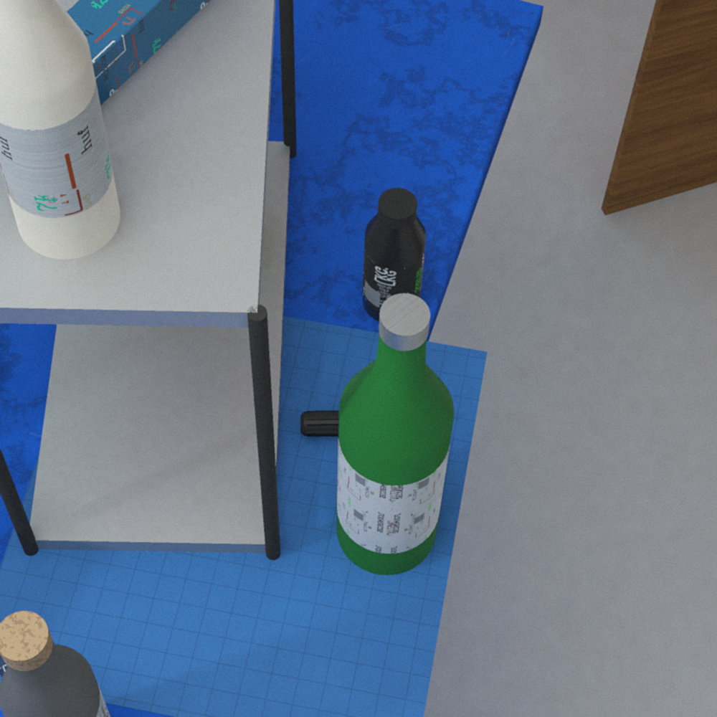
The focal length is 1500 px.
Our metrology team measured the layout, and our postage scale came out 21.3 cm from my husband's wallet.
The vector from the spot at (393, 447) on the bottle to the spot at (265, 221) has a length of 37.3 cm.
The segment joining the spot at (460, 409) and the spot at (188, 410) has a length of 21.6 cm.
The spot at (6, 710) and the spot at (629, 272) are 150.1 cm apart.
